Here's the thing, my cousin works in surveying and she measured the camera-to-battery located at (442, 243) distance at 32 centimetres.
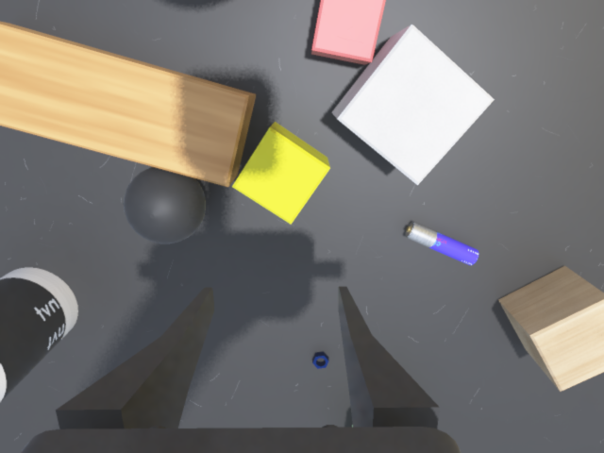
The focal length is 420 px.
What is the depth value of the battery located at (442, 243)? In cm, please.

32 centimetres

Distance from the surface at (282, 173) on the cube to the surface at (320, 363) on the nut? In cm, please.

18.4 centimetres

